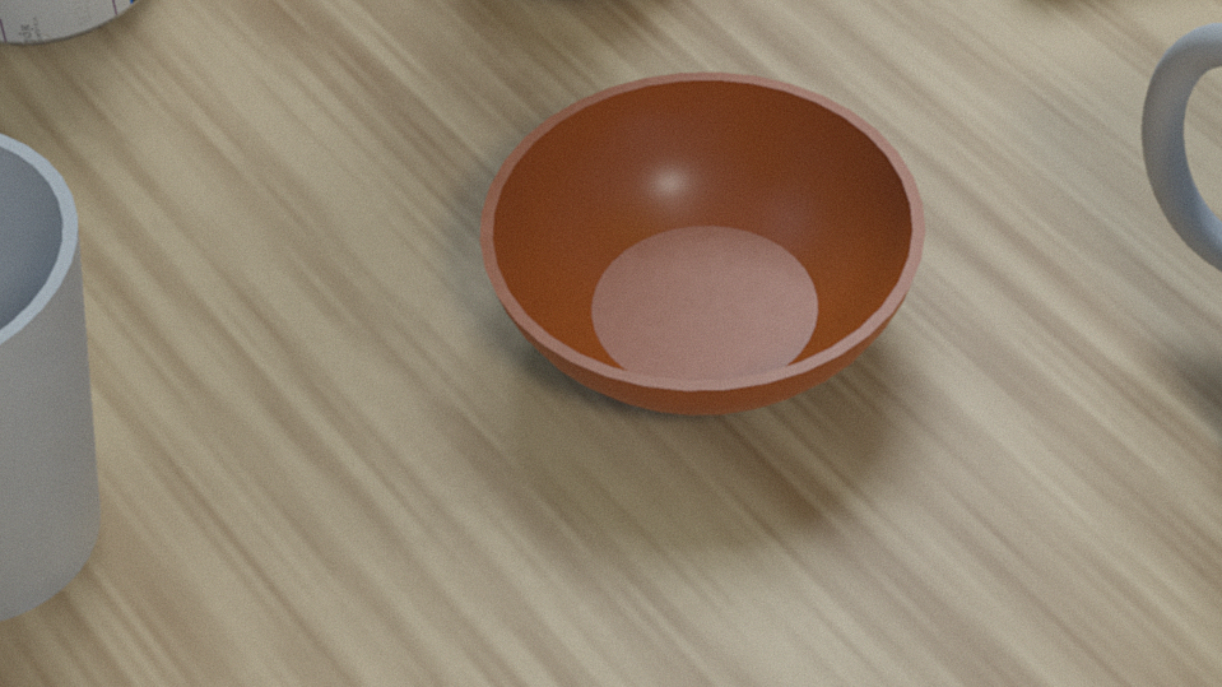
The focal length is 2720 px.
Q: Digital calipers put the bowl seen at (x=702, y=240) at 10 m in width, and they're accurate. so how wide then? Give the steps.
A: 10 m can't be right, so I'll go by the picture.
Depth ~ 63.7 cm
Edges: (481, 243), (923, 243)
Apparent size = 923 - 481 = 442 px
Actual size = depth * apparent size / focal length = 63.7 * 442 / 2720 = 10.4 cm
